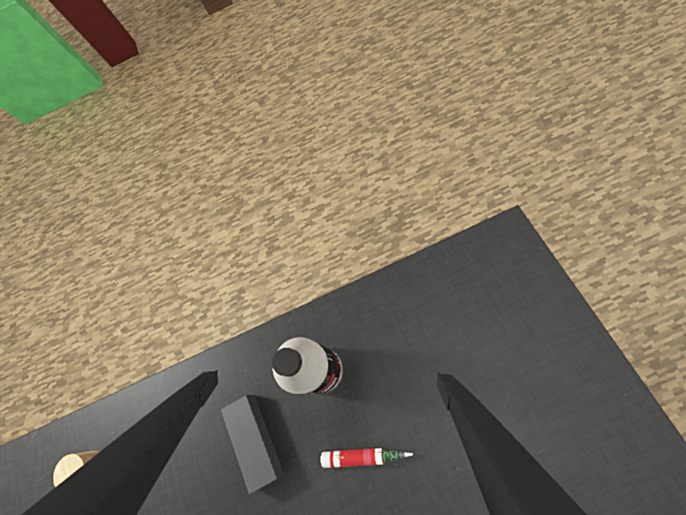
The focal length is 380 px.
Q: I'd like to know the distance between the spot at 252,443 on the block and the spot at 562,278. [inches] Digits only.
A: 19
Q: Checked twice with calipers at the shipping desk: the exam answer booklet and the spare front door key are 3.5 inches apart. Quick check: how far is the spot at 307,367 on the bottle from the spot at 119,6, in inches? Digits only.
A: 103.2
